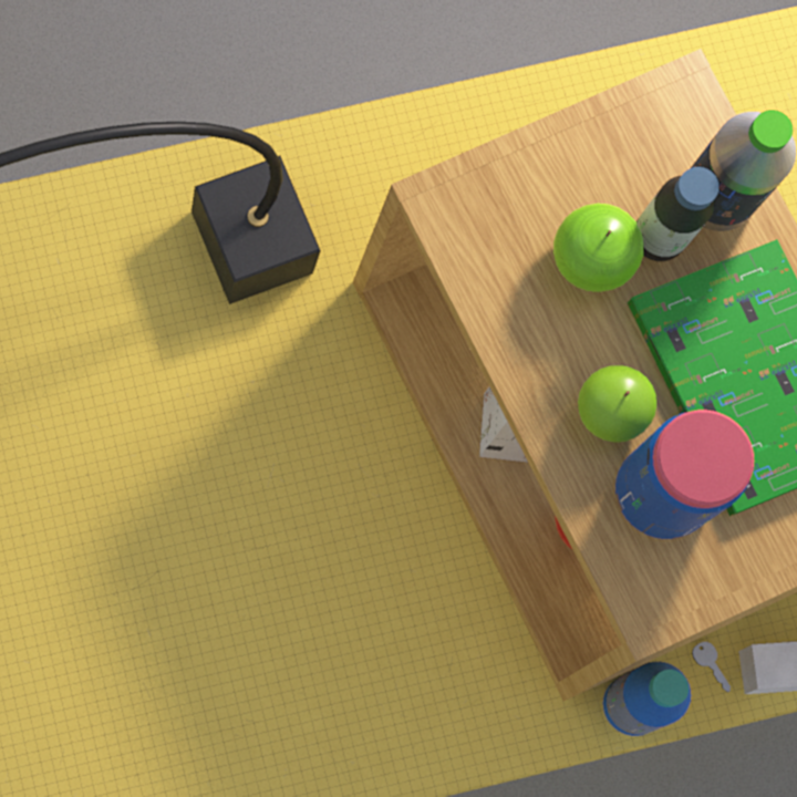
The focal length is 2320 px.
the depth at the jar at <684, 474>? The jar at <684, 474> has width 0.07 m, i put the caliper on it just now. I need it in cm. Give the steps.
Physical span ≈ 7.0 cm (as stated)
Opposite edges: (650, 436), (719, 513)
Span in pixels = √((719 - 650)² + (513 - 436)²) = 103 px
Distance from the camera = focal length · physical span / span in pixels = 2320 · 7.0 / 103 = 157.7 cm
